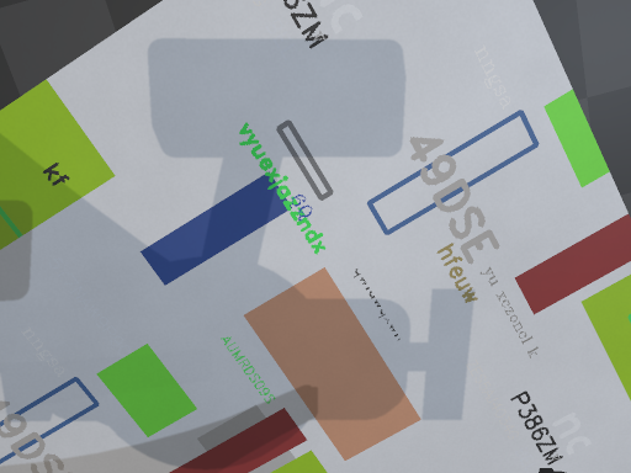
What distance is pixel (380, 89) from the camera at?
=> 12.5 cm
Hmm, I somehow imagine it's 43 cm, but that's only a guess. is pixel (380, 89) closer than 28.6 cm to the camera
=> yes
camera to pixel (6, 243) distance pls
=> 13.2 cm
